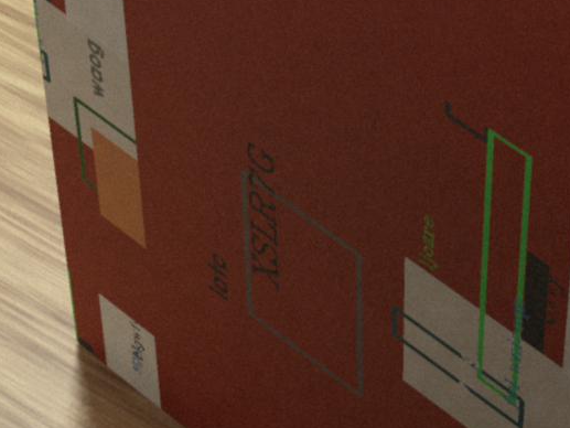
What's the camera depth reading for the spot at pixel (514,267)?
0.522 metres

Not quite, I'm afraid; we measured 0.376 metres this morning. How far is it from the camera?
0.376 metres

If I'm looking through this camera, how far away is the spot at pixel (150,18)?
0.415 metres

